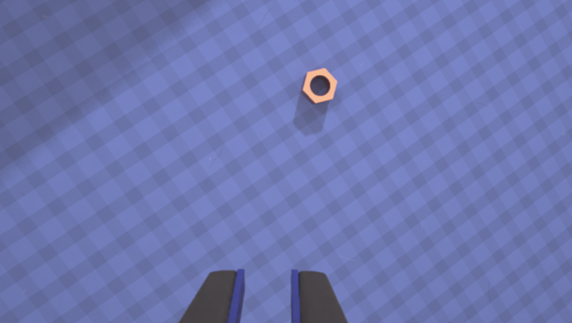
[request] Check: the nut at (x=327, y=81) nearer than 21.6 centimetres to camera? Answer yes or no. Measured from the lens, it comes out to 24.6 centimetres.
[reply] no
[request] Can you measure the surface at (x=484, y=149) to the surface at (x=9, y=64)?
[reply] It comes to 30.3 centimetres.
